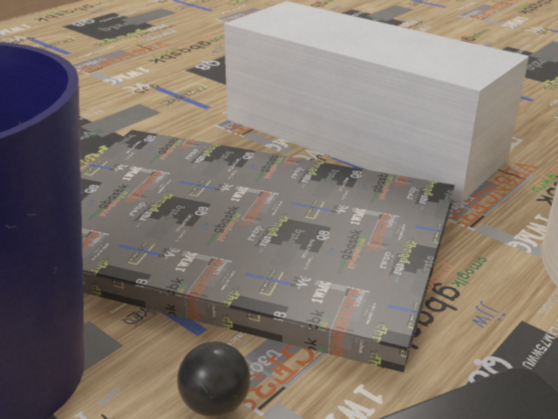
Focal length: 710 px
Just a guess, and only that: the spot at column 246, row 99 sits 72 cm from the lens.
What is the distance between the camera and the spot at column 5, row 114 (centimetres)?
The camera is 25.4 cm from the spot at column 5, row 114.
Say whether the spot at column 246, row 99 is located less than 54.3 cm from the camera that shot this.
yep
